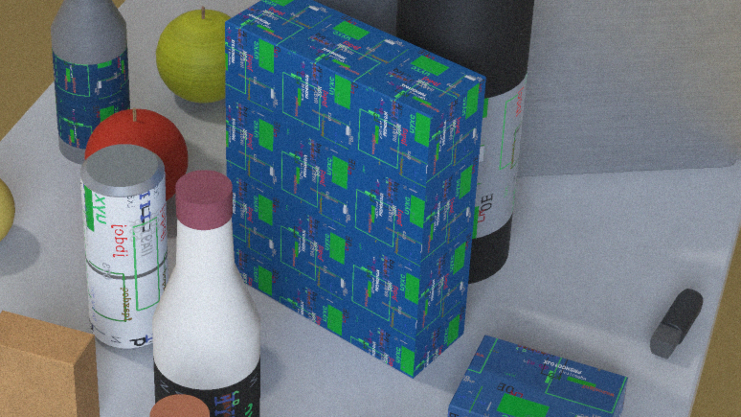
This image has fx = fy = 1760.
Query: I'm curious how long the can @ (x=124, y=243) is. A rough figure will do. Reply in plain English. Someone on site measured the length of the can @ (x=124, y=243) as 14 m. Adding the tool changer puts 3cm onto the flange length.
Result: Roughly 14cm. The 14 m figure must have the wrong number or unit.
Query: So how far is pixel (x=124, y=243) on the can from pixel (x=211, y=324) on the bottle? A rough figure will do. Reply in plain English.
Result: roughly 17cm
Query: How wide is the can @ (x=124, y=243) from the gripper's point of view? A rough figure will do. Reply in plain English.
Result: Just about 5cm.
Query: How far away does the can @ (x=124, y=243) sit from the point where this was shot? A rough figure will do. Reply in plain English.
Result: Maybe 110cm.
